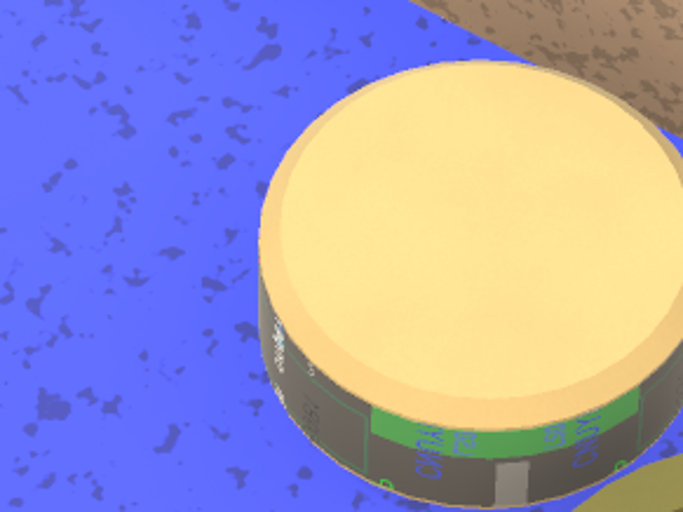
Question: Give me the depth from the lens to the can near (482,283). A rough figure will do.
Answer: The depth is 1.2 meters.

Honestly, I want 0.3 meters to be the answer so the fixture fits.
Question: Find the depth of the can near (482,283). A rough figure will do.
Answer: Looks like 1.2 meters.

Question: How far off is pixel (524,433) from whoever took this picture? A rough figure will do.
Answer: Close to 1.2 meters.

